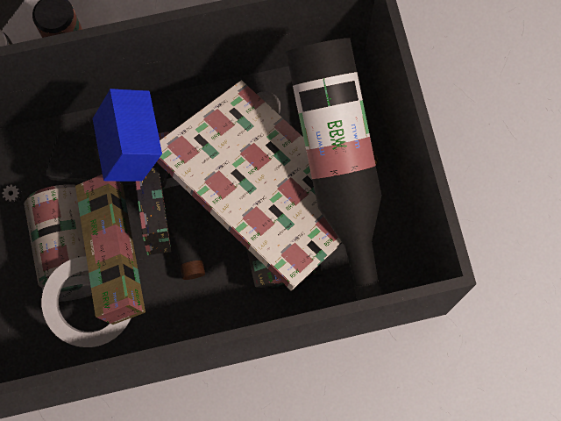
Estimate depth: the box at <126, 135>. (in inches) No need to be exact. 46 inches
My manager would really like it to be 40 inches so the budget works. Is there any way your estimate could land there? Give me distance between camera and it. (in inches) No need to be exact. 46 inches
